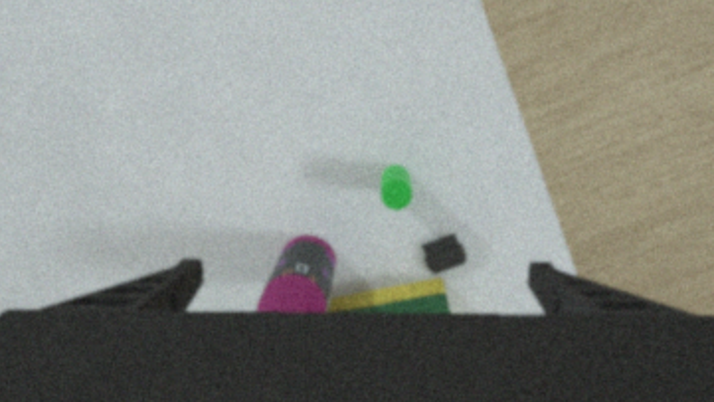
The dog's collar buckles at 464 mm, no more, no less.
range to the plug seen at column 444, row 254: 489 mm
